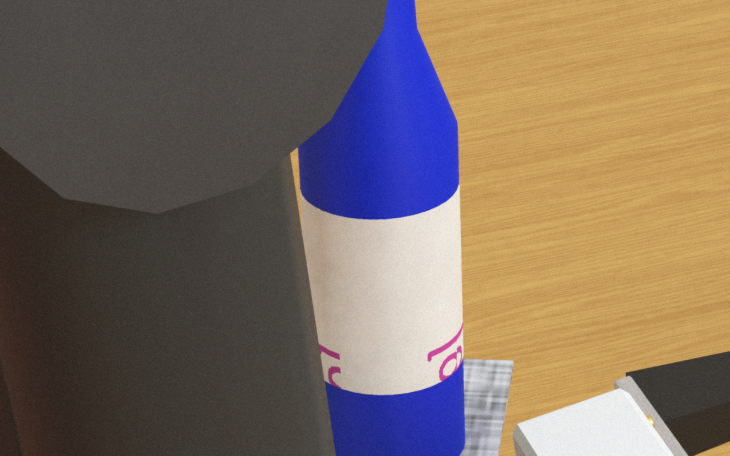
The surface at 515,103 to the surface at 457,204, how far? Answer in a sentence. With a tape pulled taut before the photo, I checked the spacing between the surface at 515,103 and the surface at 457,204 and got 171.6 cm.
In the real scene, the surface at 515,103 and the surface at 457,204 are separated by 171.6 cm, point to point.

